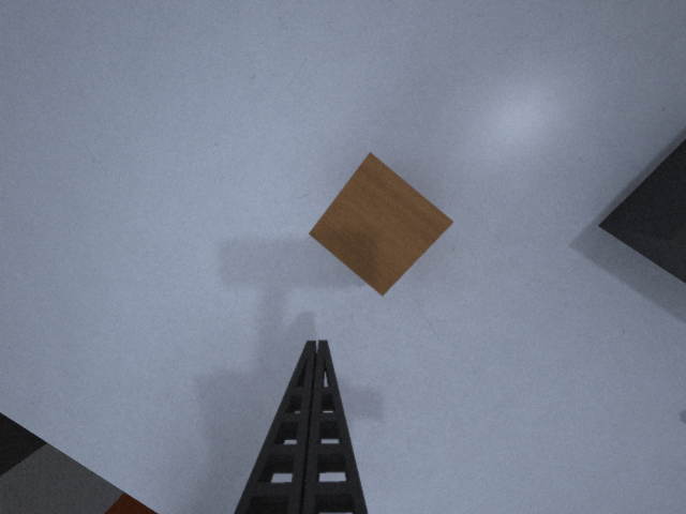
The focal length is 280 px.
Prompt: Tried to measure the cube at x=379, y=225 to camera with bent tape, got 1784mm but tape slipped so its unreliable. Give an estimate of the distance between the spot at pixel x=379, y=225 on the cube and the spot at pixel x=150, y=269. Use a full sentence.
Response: The Euclidean distance from the spot at pixel x=379, y=225 on the cube to the spot at pixel x=150, y=269 measures 188mm.

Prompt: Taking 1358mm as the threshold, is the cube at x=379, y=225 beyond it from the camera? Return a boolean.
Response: false

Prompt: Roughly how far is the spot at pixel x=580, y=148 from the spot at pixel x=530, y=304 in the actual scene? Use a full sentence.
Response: A straight line from the spot at pixel x=580, y=148 to the spot at pixel x=530, y=304 would be 83mm long.

